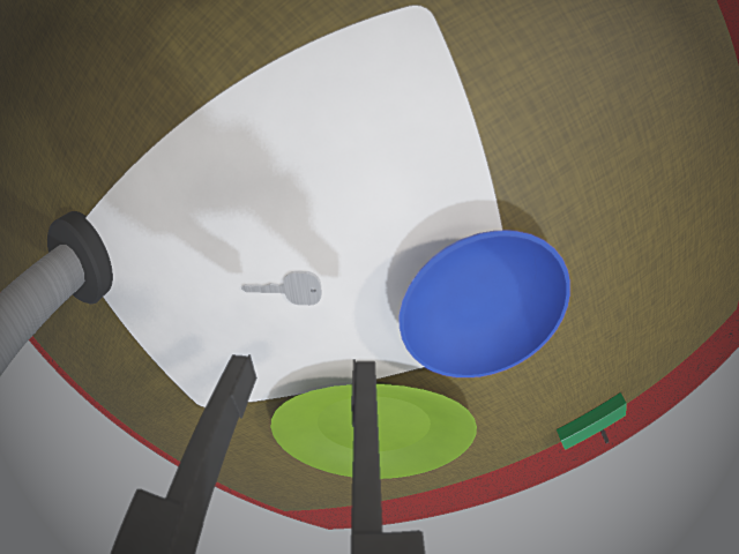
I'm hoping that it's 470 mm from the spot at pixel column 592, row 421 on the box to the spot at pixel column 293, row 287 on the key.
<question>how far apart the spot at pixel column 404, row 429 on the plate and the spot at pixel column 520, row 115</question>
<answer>298 mm.</answer>
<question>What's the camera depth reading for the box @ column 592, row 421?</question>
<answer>281 mm.</answer>
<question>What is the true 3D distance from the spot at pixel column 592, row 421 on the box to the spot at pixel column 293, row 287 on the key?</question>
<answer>398 mm.</answer>
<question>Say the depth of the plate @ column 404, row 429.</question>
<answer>286 mm.</answer>
